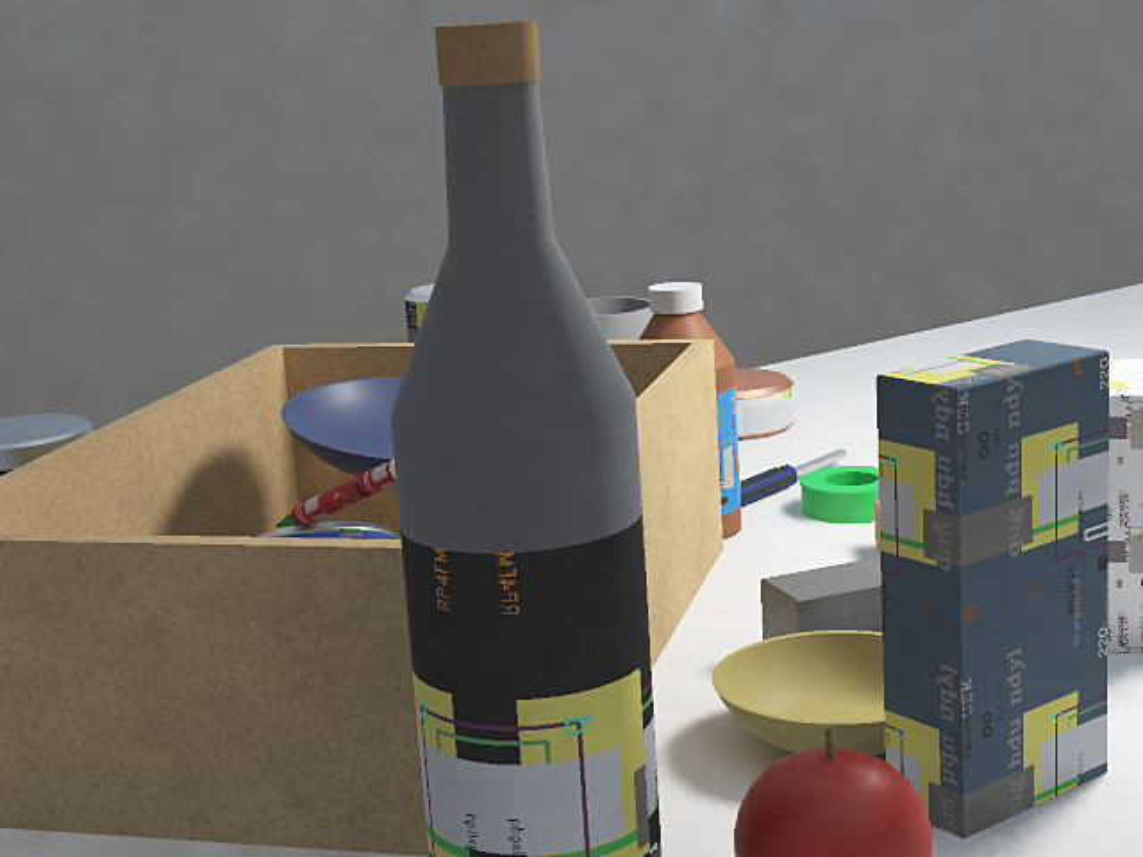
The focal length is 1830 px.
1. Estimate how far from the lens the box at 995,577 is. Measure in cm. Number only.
65.2
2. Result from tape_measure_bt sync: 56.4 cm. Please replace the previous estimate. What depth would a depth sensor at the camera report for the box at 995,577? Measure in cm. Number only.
56.4
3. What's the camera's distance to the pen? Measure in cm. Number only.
72.3
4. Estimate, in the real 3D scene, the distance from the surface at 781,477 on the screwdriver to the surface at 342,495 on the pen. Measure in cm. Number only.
32.1
